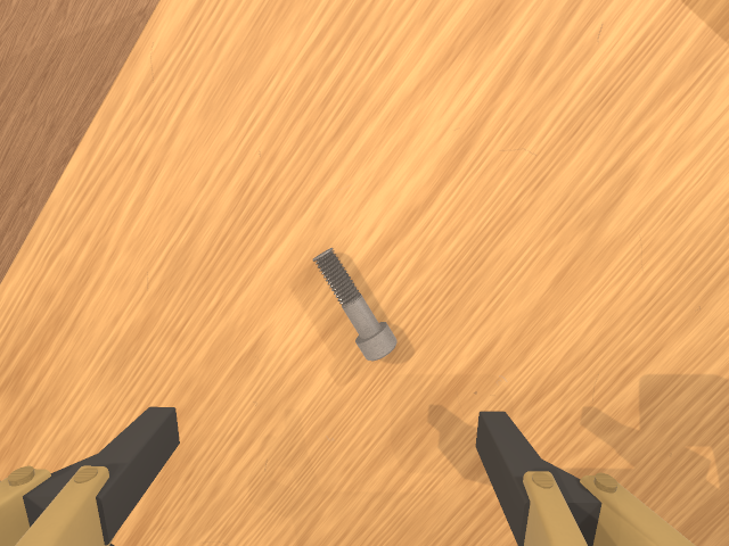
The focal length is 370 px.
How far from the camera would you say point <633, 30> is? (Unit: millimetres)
227 mm
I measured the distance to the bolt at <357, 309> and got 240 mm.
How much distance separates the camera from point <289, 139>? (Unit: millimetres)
240 mm
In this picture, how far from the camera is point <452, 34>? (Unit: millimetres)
228 mm
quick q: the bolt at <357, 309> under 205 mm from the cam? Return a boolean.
false
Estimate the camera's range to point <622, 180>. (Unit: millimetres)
244 mm
